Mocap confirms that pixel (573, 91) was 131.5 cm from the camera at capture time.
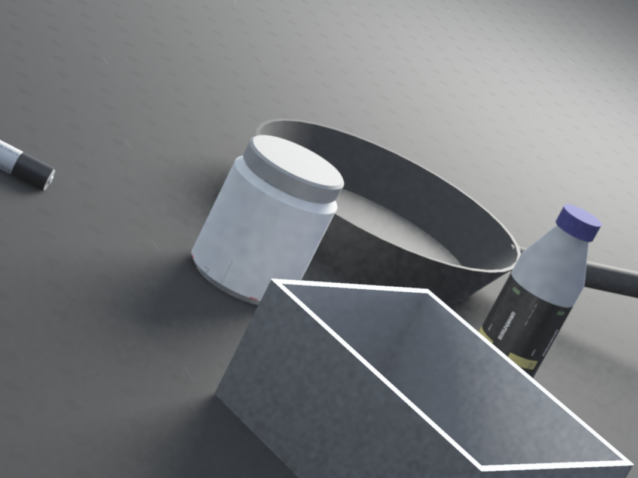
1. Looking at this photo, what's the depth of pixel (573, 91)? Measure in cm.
131.5 cm.
